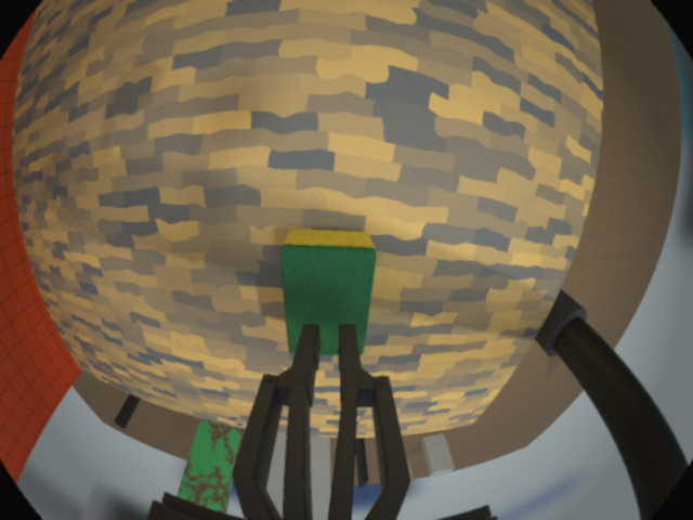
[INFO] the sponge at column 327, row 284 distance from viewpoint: 168 mm.
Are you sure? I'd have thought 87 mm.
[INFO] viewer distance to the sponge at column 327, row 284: 168 mm.
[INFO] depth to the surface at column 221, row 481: 1146 mm.
